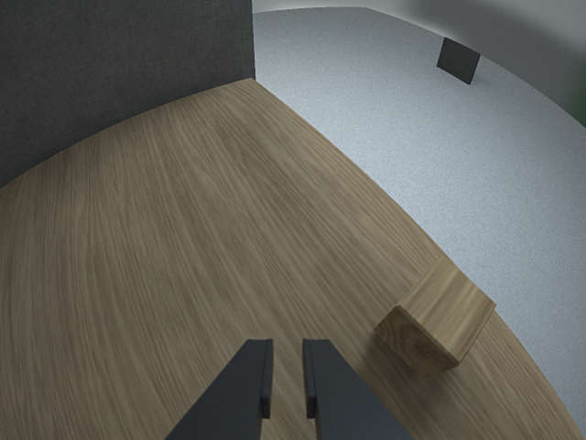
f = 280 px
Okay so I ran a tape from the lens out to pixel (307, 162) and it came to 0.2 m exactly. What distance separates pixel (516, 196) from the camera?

1.1 m

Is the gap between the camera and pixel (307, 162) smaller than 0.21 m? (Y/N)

Y

